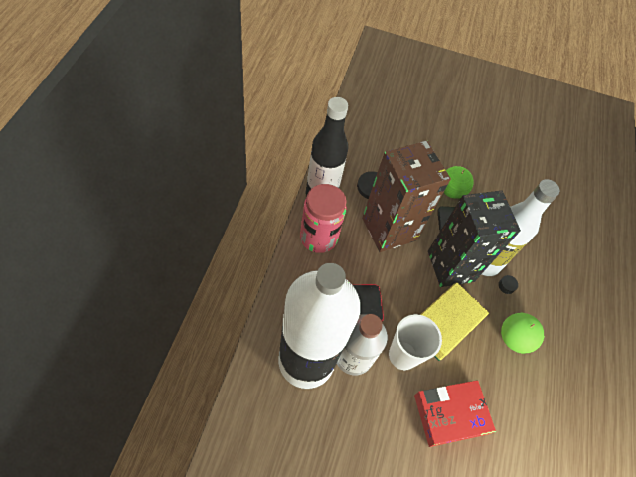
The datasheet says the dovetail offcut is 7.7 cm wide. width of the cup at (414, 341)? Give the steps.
Distance from the camera ≈ 75.8 cm
Edge pixels: (389, 353), (437, 326)
Apparent size = √((437 - 389)² + (353 - 326)²) = 55 px
Focal length ≈ 500 px
Physical size = distance from the camera × apparent size / focal length = 75.8 × 55 / 500 = 8.3 cm
